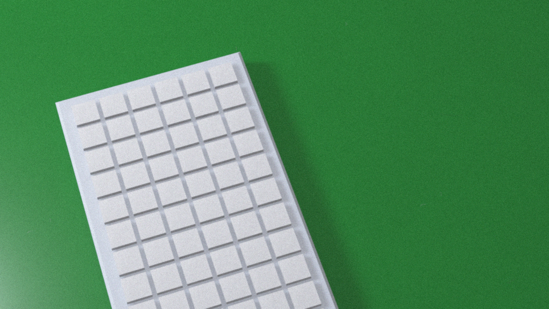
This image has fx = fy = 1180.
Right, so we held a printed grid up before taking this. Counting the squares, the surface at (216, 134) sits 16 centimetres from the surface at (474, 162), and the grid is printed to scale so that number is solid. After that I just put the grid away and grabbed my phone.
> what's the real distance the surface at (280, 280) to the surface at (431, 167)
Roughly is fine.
12 centimetres
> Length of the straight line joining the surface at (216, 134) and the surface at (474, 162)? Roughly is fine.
16 centimetres
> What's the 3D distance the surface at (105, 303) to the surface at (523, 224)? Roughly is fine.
25 centimetres
